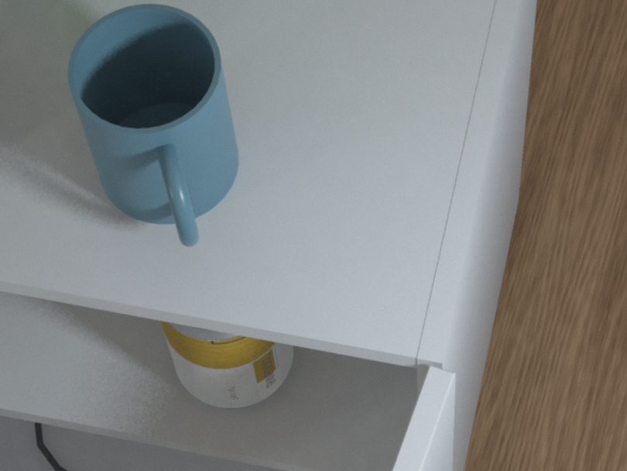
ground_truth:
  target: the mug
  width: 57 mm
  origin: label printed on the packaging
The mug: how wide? 57 mm
